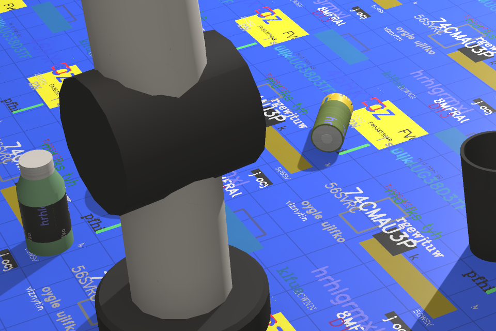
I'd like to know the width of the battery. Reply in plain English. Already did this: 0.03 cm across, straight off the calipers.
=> It looks closer to 0.03 m, so I'd double-check that 0.03 cm.
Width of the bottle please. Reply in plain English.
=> Around 0.04 m across.
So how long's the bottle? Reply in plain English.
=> Maybe 0.1 m.
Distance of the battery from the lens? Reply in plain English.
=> Somewhere near 1.34 m.
